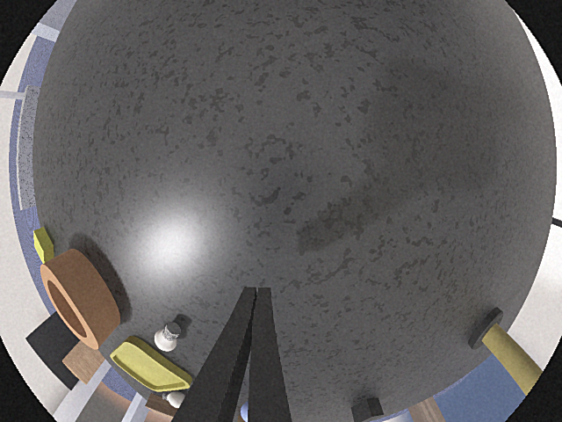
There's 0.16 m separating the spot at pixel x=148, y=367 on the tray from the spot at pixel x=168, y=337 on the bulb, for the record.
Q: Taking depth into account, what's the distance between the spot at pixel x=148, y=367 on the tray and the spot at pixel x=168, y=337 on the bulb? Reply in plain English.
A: 0.16 m
